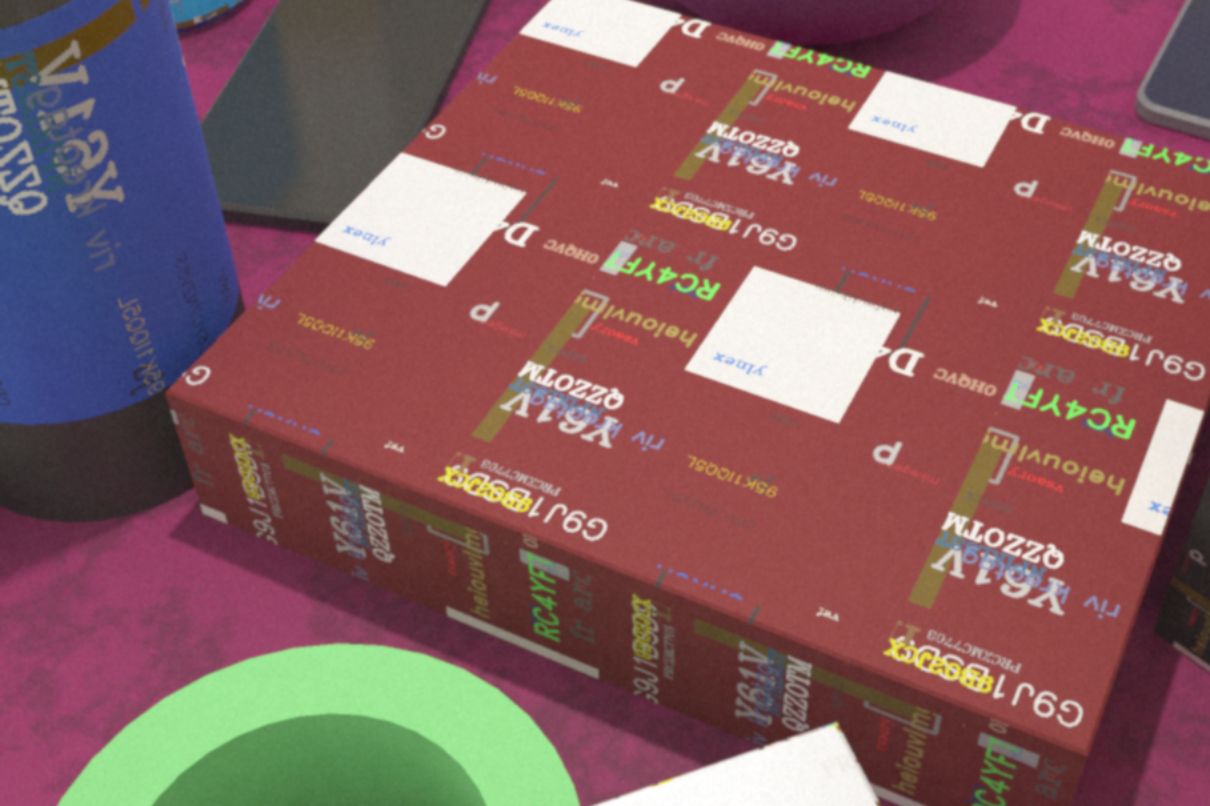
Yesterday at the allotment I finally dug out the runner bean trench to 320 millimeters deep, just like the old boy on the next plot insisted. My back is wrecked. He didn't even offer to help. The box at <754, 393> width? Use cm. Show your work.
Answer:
Distance from the camera: about 42.0 cm
Edge pixels: (322, 232), (1167, 524)
Span in the image = sqrt((1167 - 322)^2 + (524 - 232)^2) = 894 px
Focal length: about 1620 px
True span = distance from the camera * span in the image / focal length = 42.0 * 894 / 1620 = 23.2 cm
